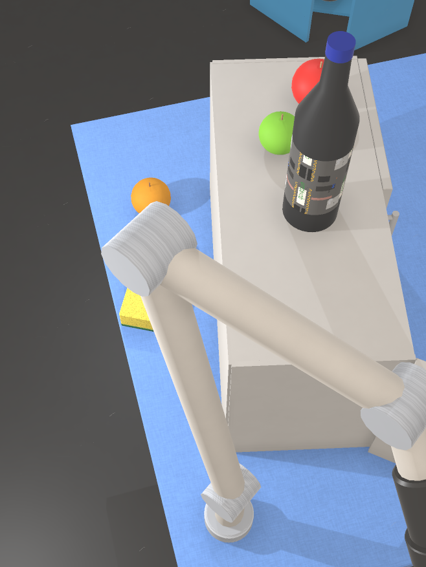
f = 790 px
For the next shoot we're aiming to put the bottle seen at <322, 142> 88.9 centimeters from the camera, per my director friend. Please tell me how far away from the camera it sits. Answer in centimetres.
90.8 centimeters.
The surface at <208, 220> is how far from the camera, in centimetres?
147.2 centimeters.
